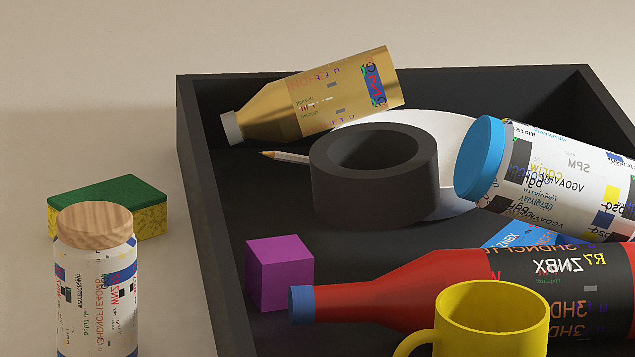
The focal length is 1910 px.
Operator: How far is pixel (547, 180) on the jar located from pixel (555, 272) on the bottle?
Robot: 0.07 m
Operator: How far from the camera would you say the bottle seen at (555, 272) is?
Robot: 1.46 m
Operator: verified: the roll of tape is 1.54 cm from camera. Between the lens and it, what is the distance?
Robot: I think there's been a mix-up: it looks like 1.54 m, not 1.54 cm.
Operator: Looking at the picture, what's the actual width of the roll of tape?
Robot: 0.1 m
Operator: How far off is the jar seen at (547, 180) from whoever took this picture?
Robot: 1.48 m
